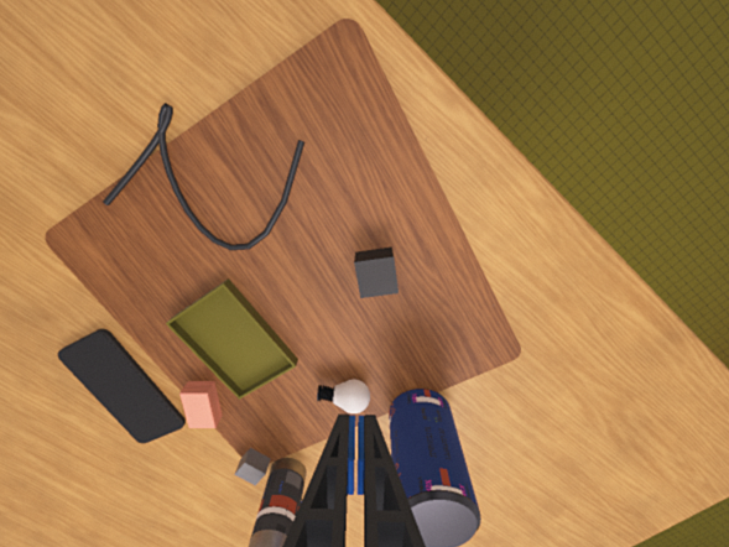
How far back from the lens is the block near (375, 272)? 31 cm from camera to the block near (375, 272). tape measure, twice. 31 cm.
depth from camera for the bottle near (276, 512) 37.2 cm.
